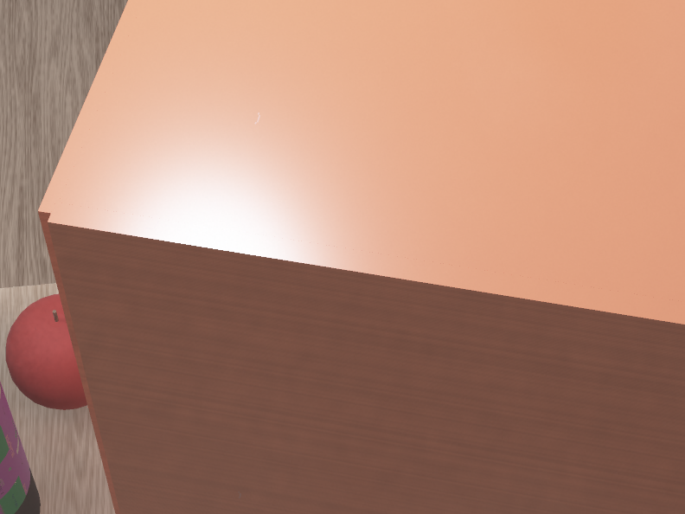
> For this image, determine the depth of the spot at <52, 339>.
87.9cm.
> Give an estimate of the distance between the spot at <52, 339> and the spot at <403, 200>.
59.8cm.
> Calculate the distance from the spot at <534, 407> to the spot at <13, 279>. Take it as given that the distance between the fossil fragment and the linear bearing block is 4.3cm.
176.6cm.
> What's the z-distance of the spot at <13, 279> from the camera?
201.7cm.
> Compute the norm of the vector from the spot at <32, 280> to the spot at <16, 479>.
123cm.
